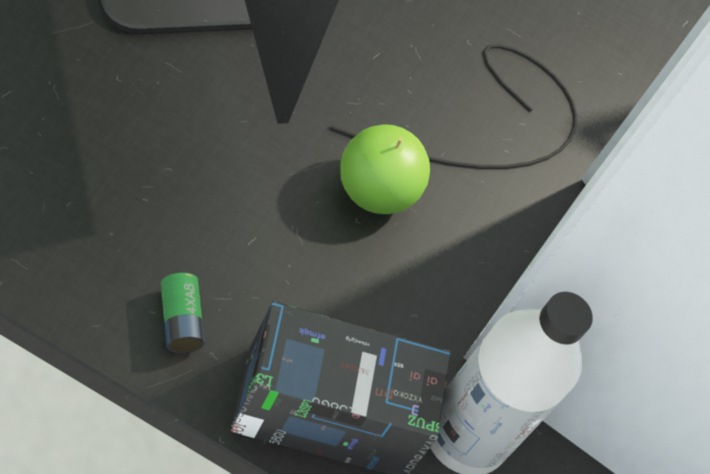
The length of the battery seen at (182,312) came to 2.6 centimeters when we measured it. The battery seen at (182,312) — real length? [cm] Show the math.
Physical size = 2.6 cm (as stated)
Answer: 2.6 cm
